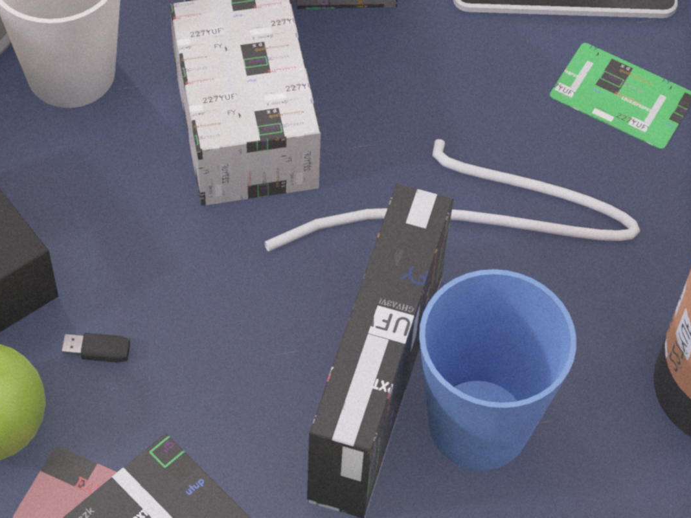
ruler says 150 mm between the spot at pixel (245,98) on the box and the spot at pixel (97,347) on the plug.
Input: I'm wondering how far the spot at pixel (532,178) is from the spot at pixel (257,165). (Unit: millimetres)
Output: 152 mm
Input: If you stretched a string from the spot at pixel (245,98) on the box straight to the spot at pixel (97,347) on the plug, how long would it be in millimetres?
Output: 150 mm
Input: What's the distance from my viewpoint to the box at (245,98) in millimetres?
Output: 940 mm
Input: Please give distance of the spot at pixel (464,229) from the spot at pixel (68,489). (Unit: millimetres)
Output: 251 mm
